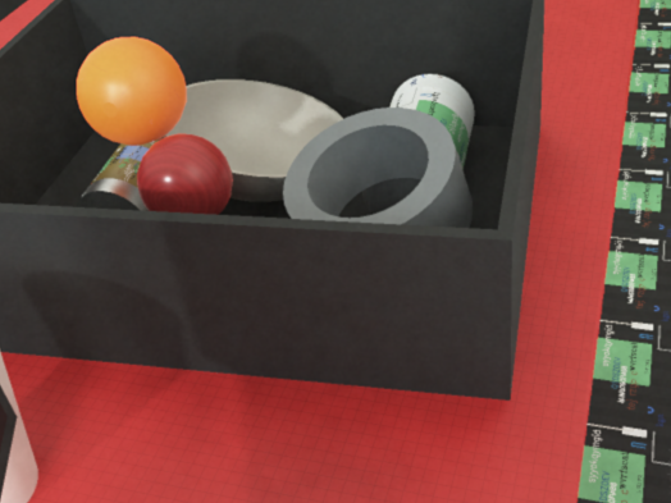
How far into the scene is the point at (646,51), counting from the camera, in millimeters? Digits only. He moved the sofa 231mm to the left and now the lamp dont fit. 2224
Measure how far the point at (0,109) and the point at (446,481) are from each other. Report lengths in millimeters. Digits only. 434
